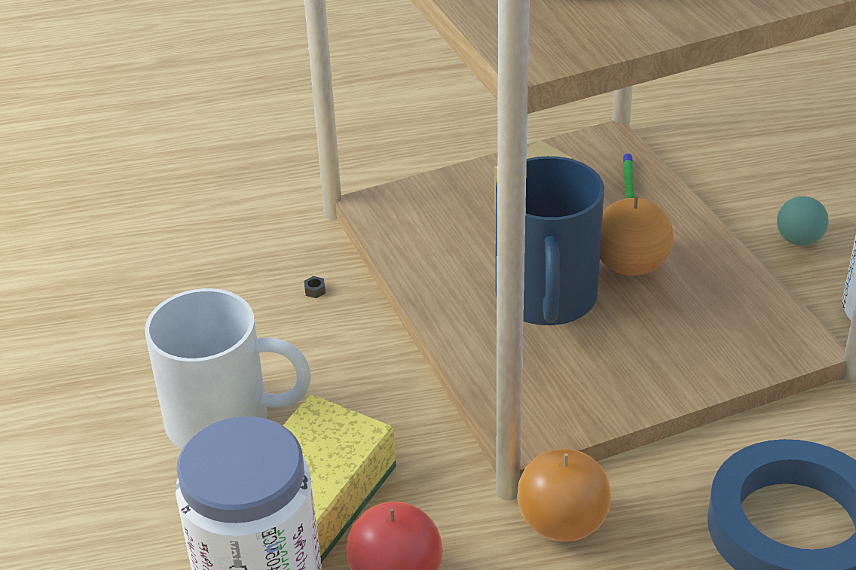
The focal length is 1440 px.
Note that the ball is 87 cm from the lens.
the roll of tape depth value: 73.5 cm
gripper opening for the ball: 3 cm
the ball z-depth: 87 cm
